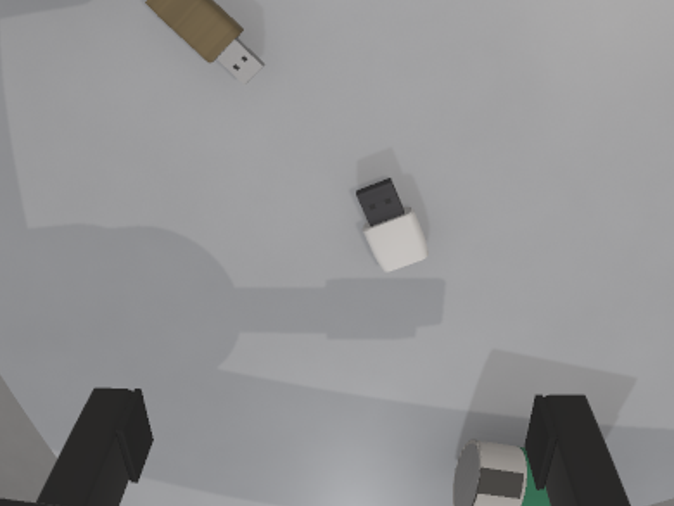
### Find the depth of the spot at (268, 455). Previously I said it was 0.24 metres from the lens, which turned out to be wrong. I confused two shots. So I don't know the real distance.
I'd estimate 0.265 metres.

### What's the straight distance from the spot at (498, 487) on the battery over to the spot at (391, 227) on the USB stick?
About 0.11 metres.

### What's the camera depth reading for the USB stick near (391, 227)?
The USB stick near (391, 227) sits about 0.208 metres away.

